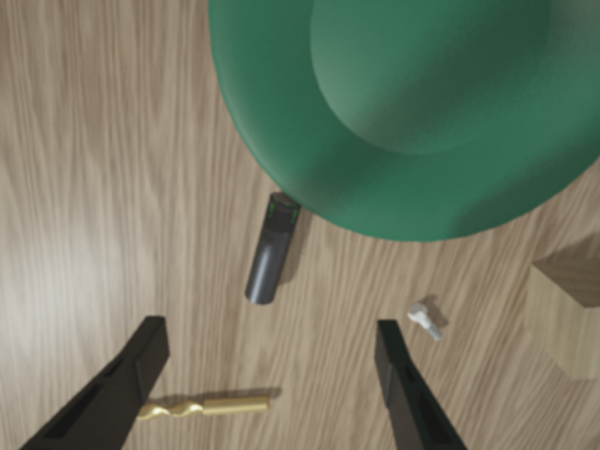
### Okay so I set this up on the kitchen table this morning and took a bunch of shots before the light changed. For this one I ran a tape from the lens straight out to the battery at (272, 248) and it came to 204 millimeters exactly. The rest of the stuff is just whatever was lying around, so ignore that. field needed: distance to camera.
The depth of the battery at (272, 248) is 204 millimeters.

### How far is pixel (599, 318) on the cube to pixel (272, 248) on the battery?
The distance from pixel (599, 318) on the cube to pixel (272, 248) on the battery is 175 millimeters.

